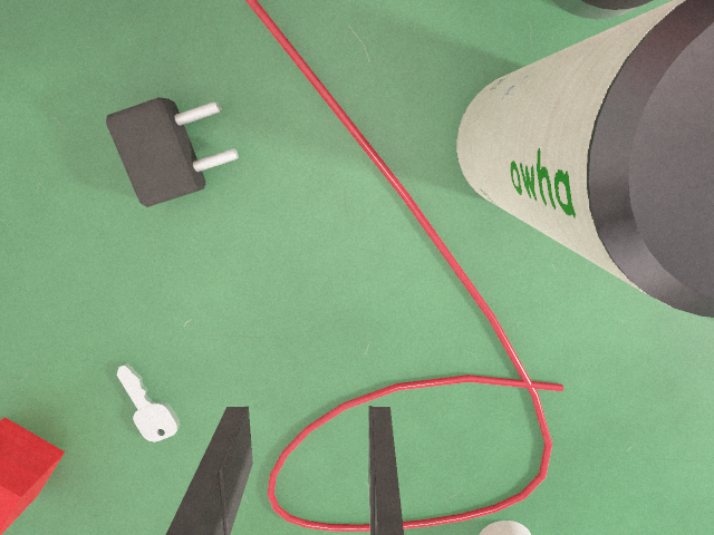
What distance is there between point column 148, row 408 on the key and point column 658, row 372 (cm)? 24cm
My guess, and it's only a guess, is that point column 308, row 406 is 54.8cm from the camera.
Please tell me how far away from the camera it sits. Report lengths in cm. 23.5cm
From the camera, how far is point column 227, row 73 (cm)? 19.6cm
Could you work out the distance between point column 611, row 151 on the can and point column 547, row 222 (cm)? 3.6cm
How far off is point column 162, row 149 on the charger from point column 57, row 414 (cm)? 14.9cm
